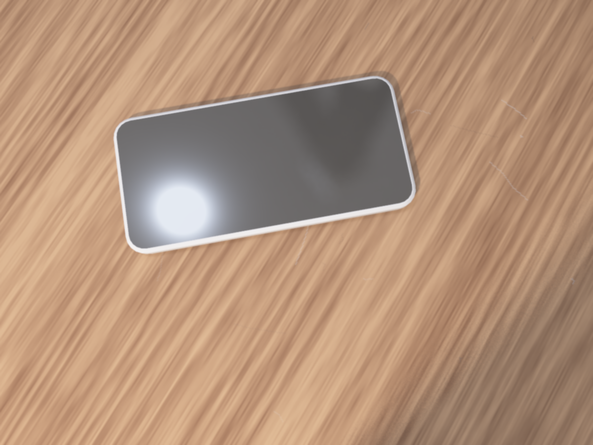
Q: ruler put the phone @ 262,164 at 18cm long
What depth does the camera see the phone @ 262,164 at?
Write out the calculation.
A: Actual span = 18.0 cm (from the question)
Endpoints: (120, 189), (404, 138)
Apparent span = sqrt((404 - 120)^2 + (189 - 138)^2) = 289 px
Focal length: about 440 px
Depth = focal length * actual span / apparent span = 440 * 18.0 / 289 = 27.4 cm
